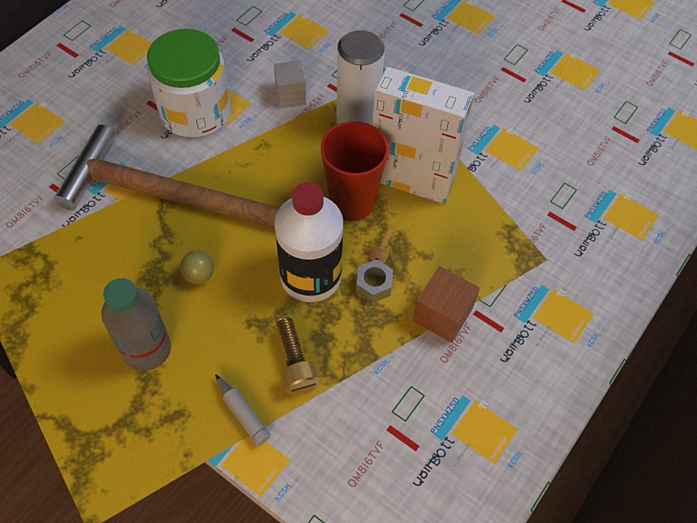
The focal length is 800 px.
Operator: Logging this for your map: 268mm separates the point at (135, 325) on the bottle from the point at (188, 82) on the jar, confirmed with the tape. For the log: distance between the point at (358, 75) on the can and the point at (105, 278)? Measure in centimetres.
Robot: I get 31.8 cm.
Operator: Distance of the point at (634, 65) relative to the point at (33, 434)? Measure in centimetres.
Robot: I get 108.9 cm.
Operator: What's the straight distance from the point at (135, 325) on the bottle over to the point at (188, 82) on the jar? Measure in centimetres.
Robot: Straight line: 26.8 cm.
